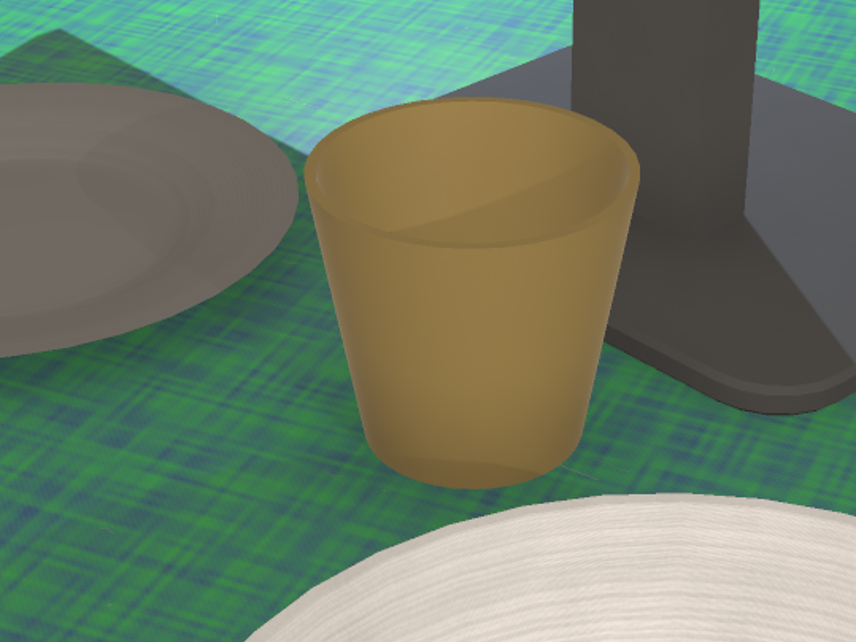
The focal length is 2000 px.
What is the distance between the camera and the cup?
approx. 49.8 cm
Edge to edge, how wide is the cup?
approx. 7.6 cm
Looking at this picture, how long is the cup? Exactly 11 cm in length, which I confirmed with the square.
11 cm
